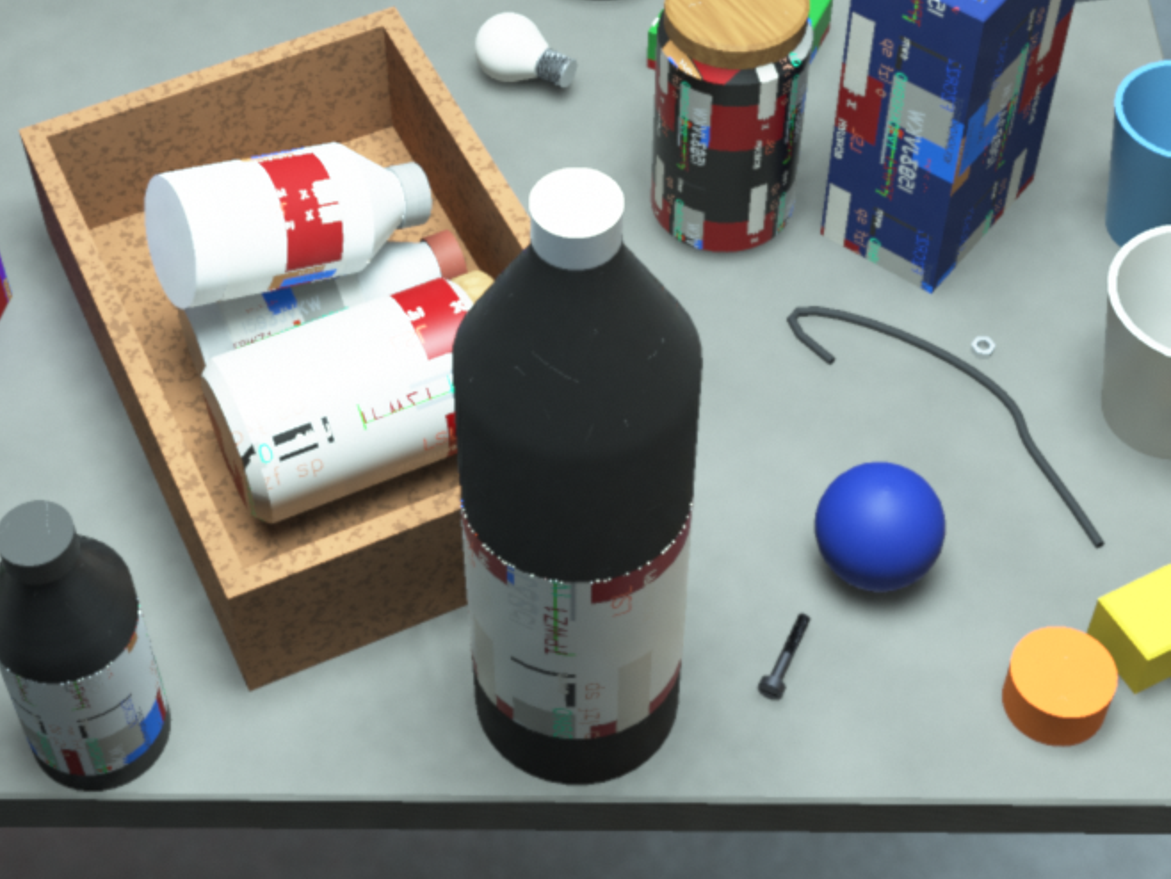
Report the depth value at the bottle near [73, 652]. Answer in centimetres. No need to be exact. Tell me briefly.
Looks like 84cm.

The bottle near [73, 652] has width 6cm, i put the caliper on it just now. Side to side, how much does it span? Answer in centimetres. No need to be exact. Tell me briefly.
6cm

